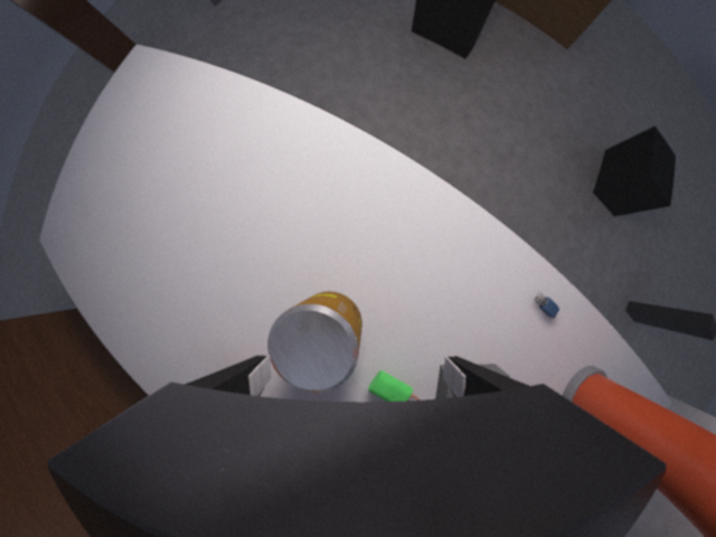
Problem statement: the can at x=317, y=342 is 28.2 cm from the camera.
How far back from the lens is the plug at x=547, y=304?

40 cm.

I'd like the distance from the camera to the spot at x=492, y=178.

162 cm.

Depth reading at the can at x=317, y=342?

28.2 cm.

